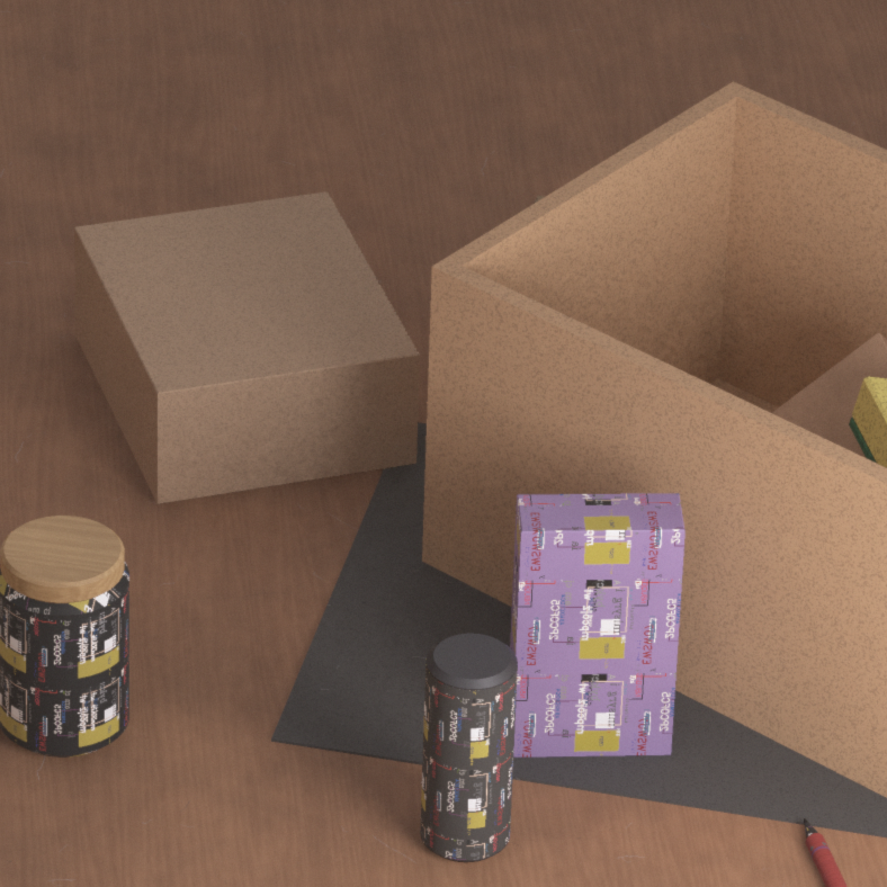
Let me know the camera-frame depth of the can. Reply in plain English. 11.4ft or so.
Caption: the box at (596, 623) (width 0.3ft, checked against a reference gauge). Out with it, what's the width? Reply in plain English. 0.3ft wide.
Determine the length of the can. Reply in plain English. 0.4ft.
